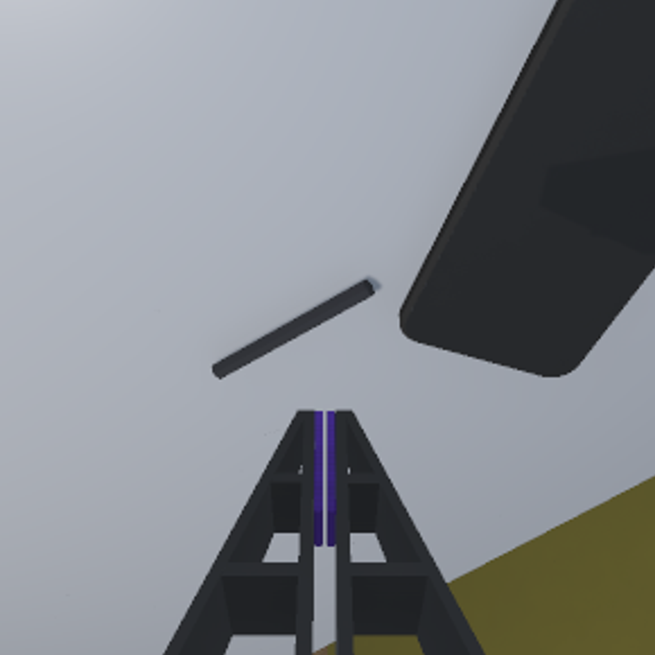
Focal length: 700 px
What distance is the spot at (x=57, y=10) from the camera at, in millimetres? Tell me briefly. The scene depth at the spot at (x=57, y=10) is 192 mm.
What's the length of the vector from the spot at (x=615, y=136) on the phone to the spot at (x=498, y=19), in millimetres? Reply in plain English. Straight-line distance, the spot at (x=615, y=136) on the phone to the spot at (x=498, y=19): 48 mm.
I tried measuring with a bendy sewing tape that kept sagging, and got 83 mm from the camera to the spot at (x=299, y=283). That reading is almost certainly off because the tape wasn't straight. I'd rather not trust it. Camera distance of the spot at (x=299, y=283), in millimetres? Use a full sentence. The z-distance from the camera to the spot at (x=299, y=283) is 251 mm.
